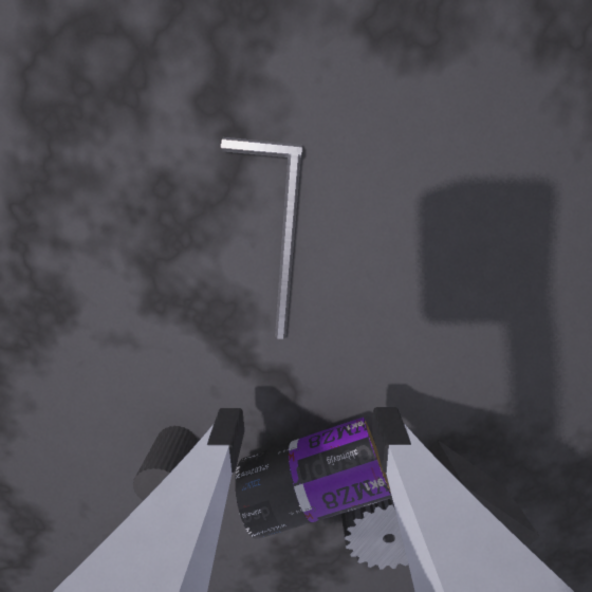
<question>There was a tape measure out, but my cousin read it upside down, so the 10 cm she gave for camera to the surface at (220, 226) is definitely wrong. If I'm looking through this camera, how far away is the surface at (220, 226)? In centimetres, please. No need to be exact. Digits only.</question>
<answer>13</answer>
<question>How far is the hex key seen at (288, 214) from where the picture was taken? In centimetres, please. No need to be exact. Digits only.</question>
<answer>13</answer>
